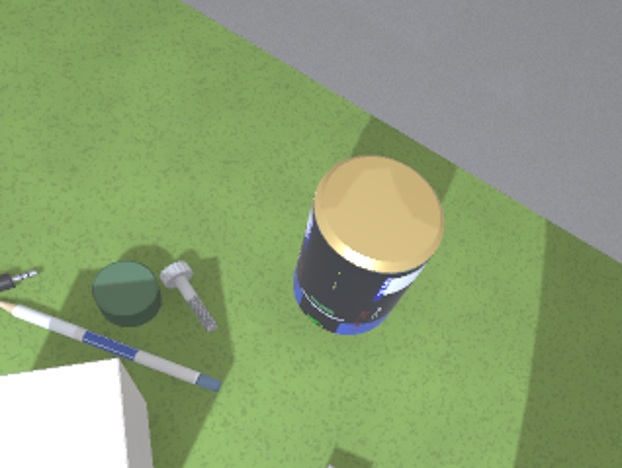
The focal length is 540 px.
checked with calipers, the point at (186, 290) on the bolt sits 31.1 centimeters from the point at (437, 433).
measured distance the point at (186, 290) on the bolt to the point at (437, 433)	31.1 centimeters
